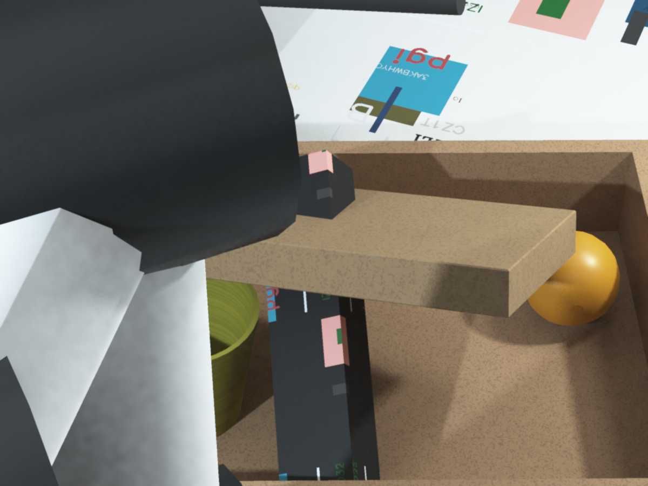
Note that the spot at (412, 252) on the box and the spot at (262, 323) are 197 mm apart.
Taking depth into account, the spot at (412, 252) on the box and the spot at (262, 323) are 197 mm apart.
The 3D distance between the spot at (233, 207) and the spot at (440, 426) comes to 493 mm.
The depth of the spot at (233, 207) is 495 mm.
